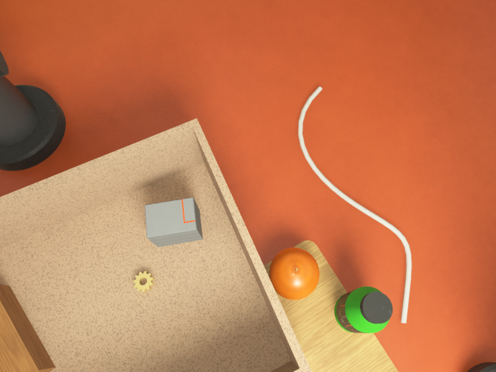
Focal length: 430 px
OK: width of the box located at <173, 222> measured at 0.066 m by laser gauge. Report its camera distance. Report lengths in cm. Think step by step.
Real span = 6.6 cm (given)
Endpoints: (146, 227), (200, 217)
Apparent span = sqrt((200 - 146)^2 + (227 - 217)^2) = 55 px
Depth = focal length * real span / apparent span = 430 * 6.6 / 55 = 51.6 cm
